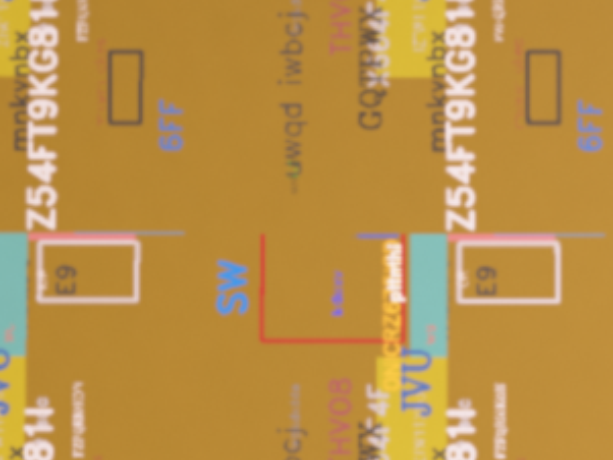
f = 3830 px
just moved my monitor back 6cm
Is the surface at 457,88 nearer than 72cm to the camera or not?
yes

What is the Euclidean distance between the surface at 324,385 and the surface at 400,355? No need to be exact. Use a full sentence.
The 3D distance between the surface at 324,385 and the surface at 400,355 comes to 1cm.

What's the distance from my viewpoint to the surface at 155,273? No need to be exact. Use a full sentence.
The distance from the camera to the surface at 155,273 is 53cm.

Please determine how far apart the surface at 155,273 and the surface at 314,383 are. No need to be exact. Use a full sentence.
As the crow flies, the surface at 155,273 to the surface at 314,383 is 3cm.

